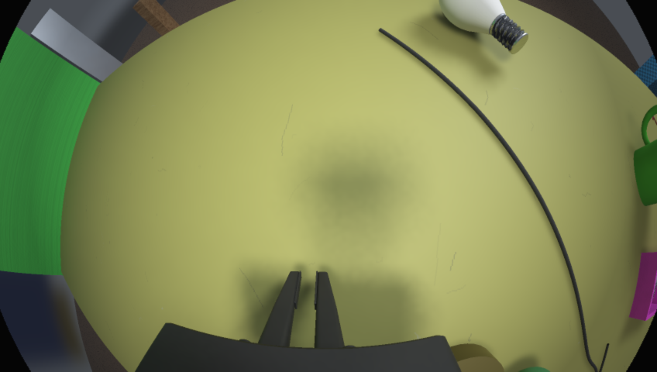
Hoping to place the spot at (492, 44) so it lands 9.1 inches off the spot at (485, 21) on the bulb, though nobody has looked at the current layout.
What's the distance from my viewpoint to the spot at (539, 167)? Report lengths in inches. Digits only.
4.2

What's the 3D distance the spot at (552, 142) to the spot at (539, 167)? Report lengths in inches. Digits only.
1.2

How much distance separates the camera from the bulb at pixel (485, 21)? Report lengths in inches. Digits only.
4.1

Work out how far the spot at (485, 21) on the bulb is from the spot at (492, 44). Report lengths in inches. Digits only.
1.6

